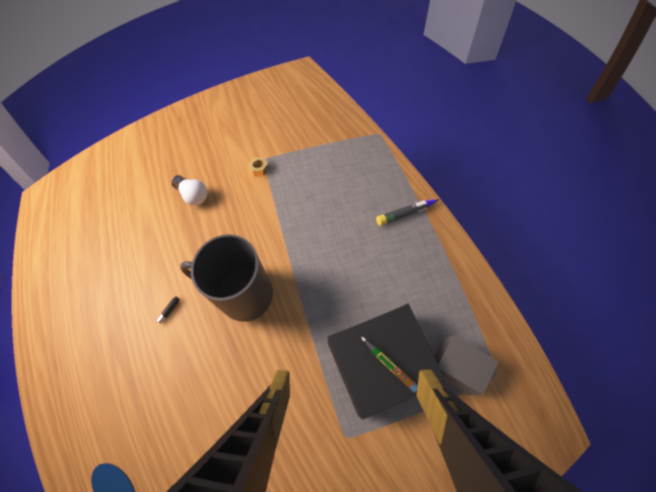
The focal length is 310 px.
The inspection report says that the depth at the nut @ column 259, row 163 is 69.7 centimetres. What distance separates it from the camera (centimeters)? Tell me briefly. I'll go with the given 69.7 cm.
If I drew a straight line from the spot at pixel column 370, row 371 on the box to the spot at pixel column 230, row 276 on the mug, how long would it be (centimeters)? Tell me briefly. Straight line: 31.4 cm.
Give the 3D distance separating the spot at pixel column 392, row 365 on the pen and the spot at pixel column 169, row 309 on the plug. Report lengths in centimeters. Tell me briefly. 41.4 cm
